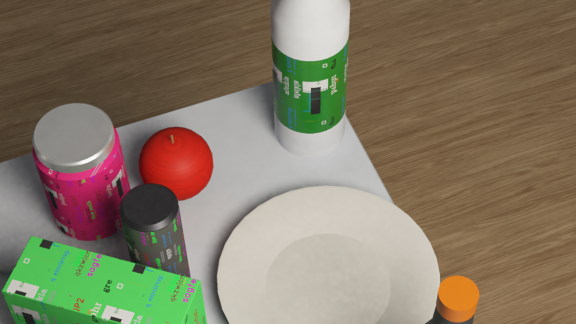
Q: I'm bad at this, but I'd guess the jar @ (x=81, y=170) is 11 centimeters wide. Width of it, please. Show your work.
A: Depth ≈ 105.2 cm
Endpoints: (42, 185), (123, 158)
Size in pixels = √((123 - 42)² + (185 - 158)²) = 85 px
Focal length ≈ 1100 px
Actual size = depth × size in pixels / focal length = 105.2 × 85 / 1100 = 8.1 cm
